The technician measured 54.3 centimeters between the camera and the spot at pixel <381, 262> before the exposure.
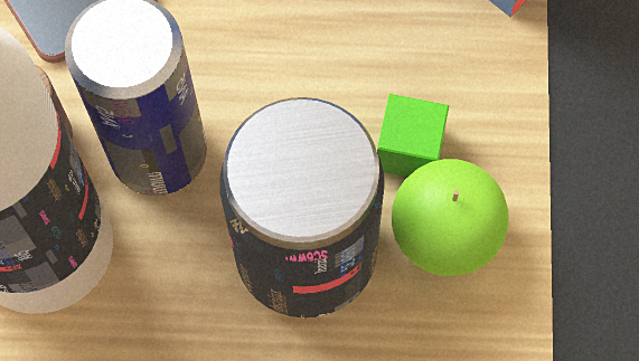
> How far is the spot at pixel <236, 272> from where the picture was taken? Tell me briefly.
The depth of the spot at pixel <236, 272> is 54.2 centimeters.
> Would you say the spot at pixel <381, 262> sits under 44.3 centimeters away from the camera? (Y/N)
N
